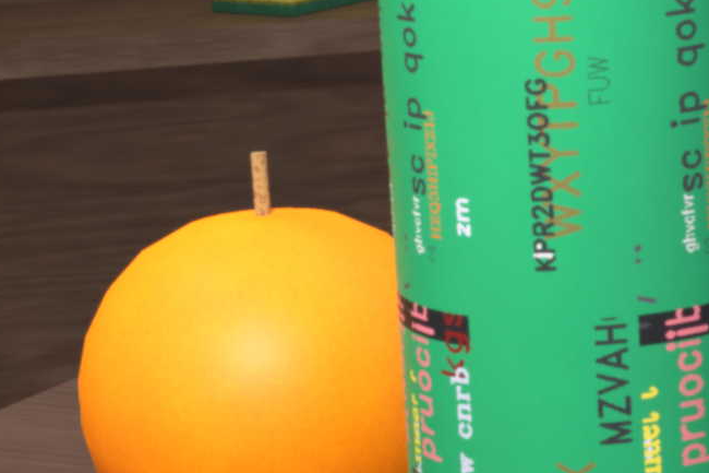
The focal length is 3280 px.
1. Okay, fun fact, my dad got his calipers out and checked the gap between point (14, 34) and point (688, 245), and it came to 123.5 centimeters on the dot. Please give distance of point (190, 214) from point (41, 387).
~12.6 centimeters.
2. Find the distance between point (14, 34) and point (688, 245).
123.5 centimeters.
